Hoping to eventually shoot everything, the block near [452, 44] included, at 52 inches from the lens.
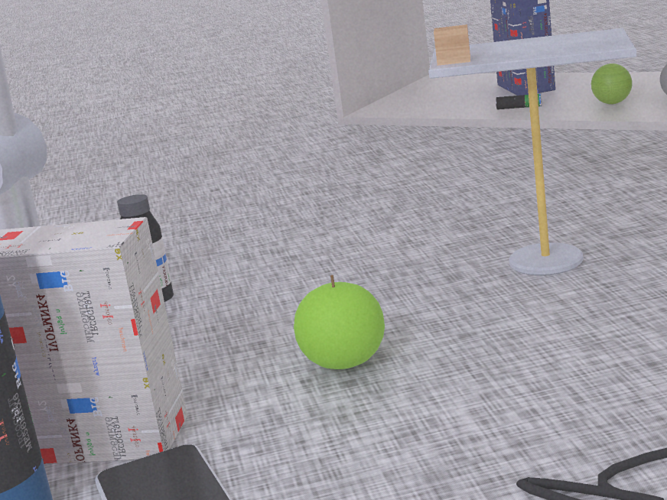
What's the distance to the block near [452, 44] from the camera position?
Looks like 39.8 inches.
